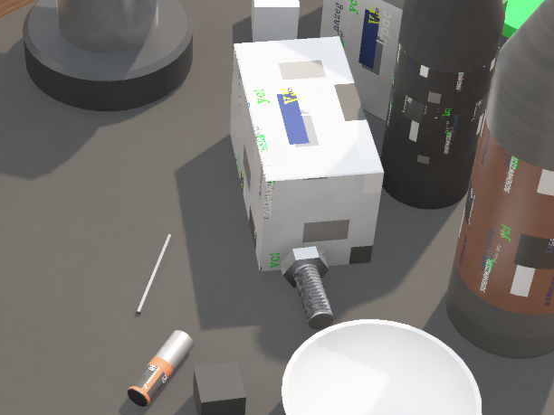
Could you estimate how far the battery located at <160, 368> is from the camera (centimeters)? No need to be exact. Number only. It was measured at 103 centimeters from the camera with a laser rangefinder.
103
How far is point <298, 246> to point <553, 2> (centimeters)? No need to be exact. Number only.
32
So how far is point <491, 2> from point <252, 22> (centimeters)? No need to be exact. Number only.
36
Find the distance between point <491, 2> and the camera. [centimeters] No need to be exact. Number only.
106
